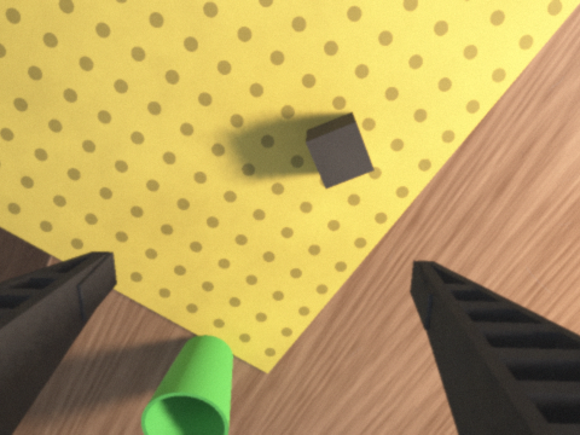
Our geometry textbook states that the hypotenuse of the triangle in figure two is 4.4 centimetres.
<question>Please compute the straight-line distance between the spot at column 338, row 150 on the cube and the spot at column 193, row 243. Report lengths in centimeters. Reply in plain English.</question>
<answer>Between the spot at column 338, row 150 on the cube and the spot at column 193, row 243, the distance is 15 centimetres.</answer>
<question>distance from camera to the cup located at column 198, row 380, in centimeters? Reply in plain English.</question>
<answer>The z-distance from the camera to the cup located at column 198, row 380 is 37.5 centimetres.</answer>
